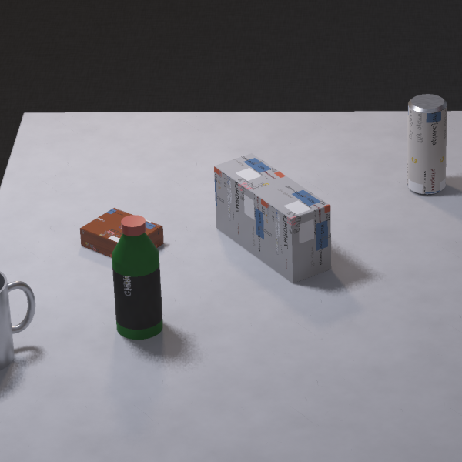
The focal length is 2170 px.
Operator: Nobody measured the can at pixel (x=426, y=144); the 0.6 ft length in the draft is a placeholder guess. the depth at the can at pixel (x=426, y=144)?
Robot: Estimated at 9.7 ft.
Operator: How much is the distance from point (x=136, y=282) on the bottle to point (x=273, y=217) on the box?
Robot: ~0.8 ft
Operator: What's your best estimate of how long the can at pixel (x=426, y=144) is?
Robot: About 0.5 ft.
